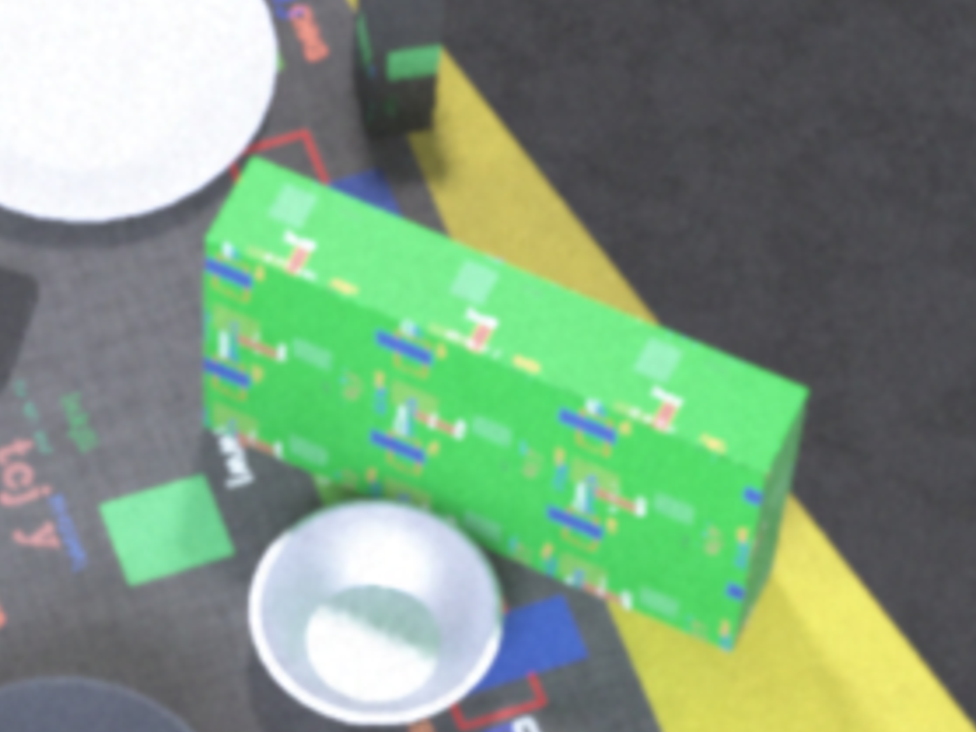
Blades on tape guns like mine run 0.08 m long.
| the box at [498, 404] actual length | 0.31 m |
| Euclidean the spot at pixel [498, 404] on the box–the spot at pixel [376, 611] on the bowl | 0.16 m |
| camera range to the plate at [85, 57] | 3.11 m |
